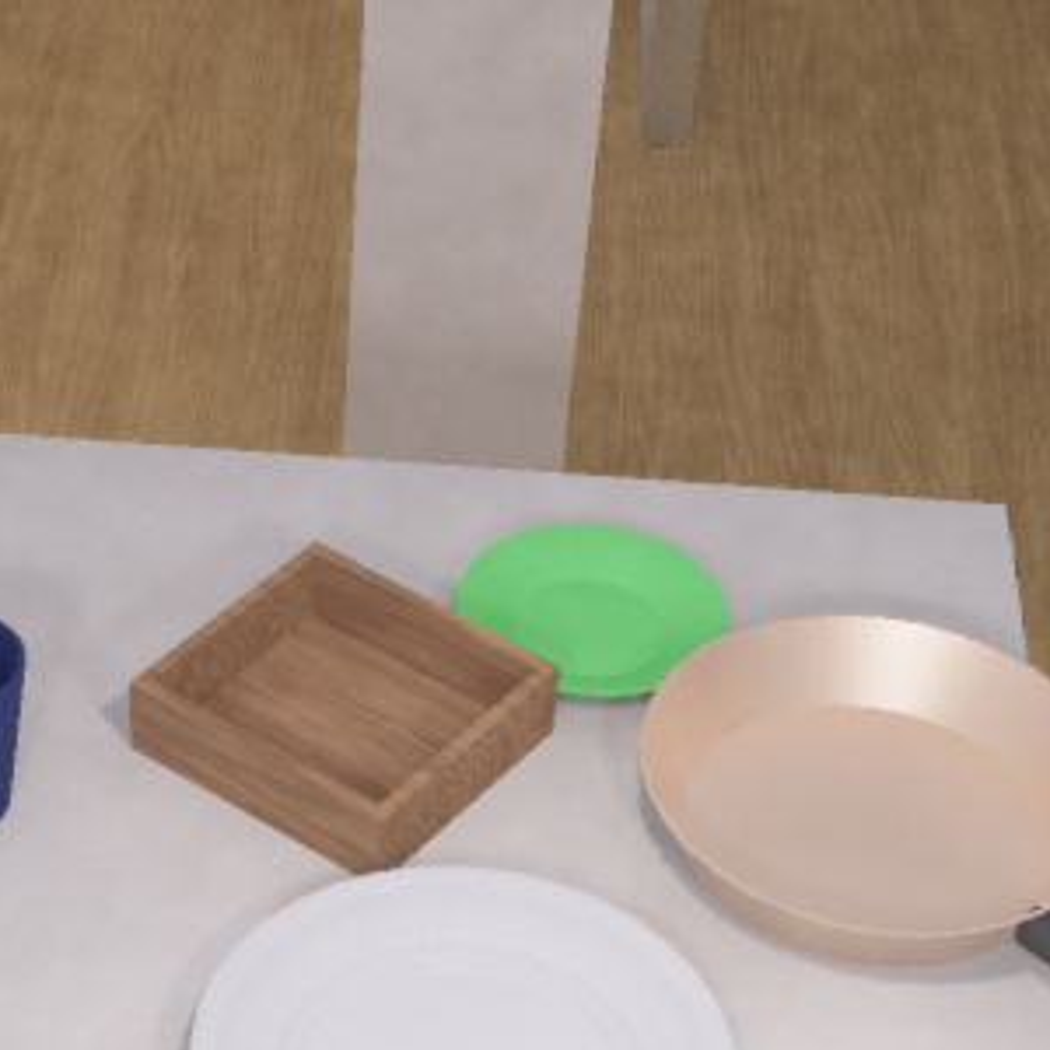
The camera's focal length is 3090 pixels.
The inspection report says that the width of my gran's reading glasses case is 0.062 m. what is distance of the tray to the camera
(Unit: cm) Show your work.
Actual span ≈ 17.2 cm
Opposite edges: (201, 626), (488, 788)
Span in the image = √((488 - 201)² + (788 - 626)²) = 330 px
Distance from the camera = focal length × actual span / span in the image = 3090 × 17.2 / 330 = 161.1 cm
